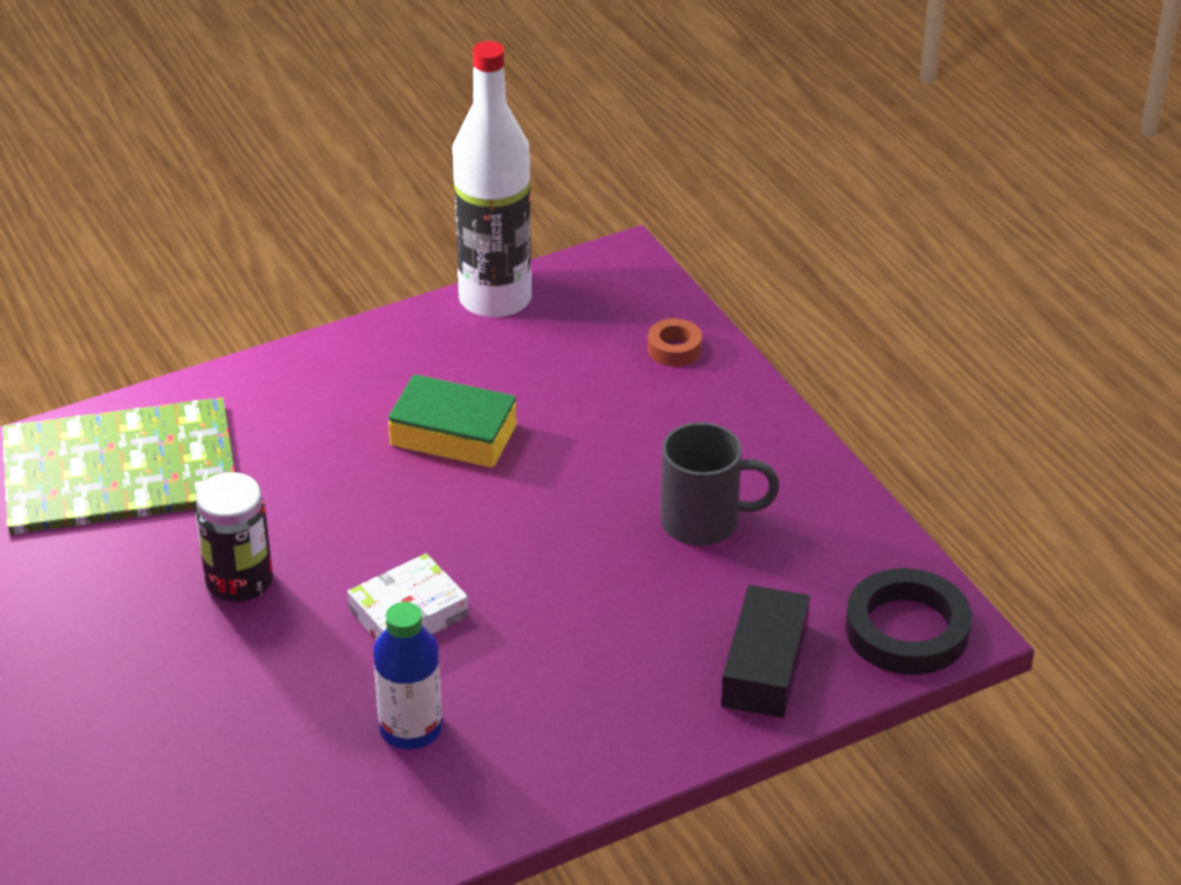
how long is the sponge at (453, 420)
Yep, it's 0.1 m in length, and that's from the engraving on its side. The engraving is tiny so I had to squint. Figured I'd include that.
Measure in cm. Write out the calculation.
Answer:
Real size ≈ 10.0 cm (given)
No estimate is needed, so the answer is 10.0 cm.
